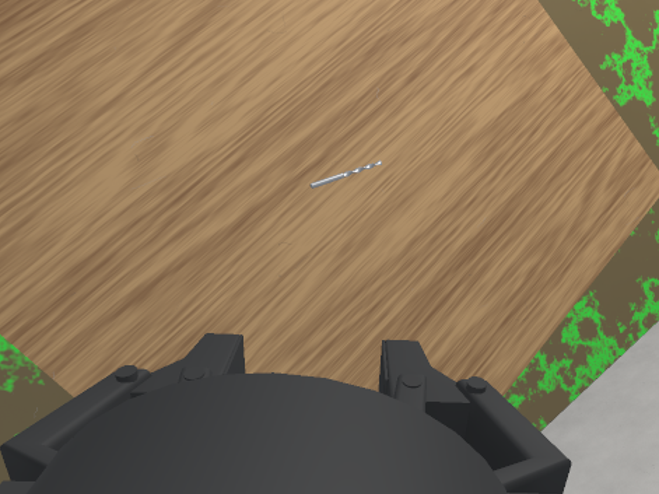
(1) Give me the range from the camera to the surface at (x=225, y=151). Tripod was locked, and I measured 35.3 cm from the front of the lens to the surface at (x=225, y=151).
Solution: 35.3 cm
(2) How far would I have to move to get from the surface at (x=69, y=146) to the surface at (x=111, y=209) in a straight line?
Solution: 4.6 cm
